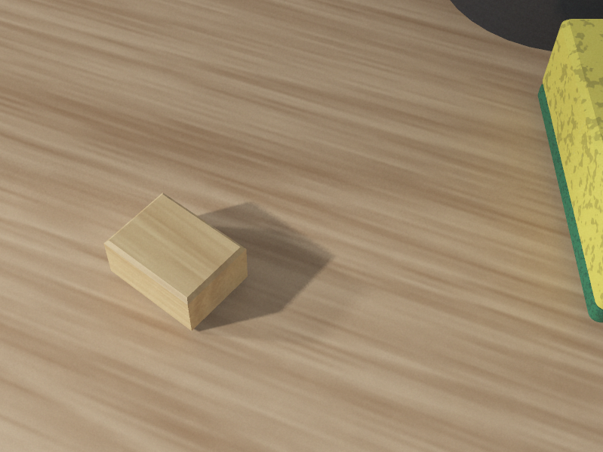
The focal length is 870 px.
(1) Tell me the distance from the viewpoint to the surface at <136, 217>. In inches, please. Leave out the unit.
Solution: 10.7
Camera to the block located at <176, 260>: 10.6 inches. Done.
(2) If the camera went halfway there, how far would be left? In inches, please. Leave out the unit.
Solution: 5.3
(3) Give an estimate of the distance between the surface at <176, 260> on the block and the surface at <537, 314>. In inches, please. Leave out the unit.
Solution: 4.5
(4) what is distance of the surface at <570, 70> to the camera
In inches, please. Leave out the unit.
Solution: 11.9
